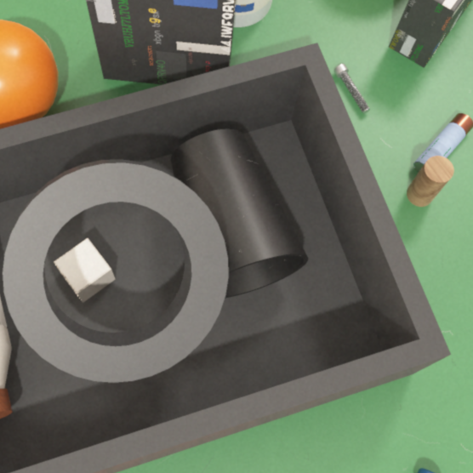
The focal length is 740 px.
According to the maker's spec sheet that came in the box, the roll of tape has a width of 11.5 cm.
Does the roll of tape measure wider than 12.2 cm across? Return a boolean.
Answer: False
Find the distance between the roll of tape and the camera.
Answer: 39 cm
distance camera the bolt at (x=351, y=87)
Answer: 52.4 cm
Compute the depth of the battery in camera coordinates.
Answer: 50.2 cm
